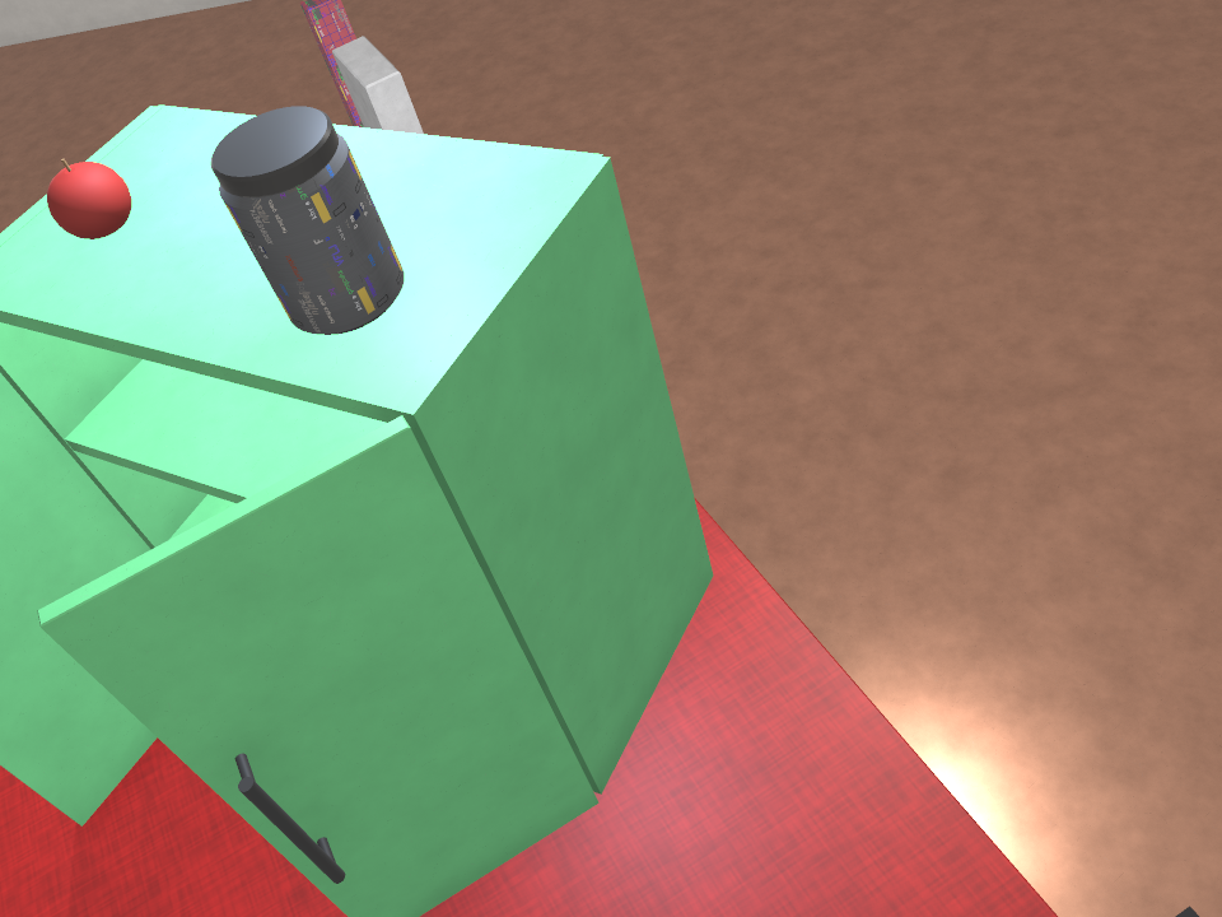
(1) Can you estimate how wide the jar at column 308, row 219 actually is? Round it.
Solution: 8 cm
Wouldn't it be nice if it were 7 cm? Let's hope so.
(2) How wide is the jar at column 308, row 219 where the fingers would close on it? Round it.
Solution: 8 cm
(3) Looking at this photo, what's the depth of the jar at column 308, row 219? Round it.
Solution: 68 cm
